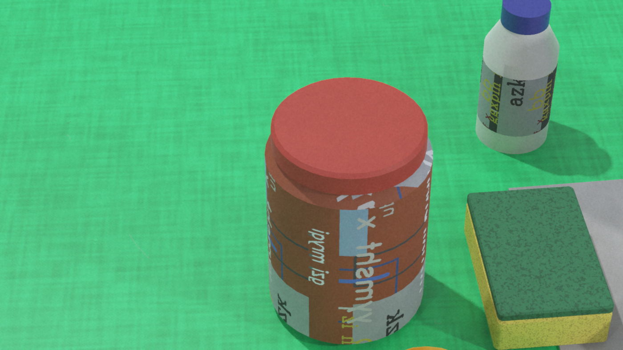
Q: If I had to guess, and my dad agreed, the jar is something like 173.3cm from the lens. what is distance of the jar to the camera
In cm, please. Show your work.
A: Real size ~ 8.6 cm
Endpoints: (266, 210), (428, 210)
Apparent size = 428 - 266 = 162 px
Focal length ~ 1370 px
Distance = focal length * real size / apparent size = 1370 * 8.6 / 162 = 72.7 cm
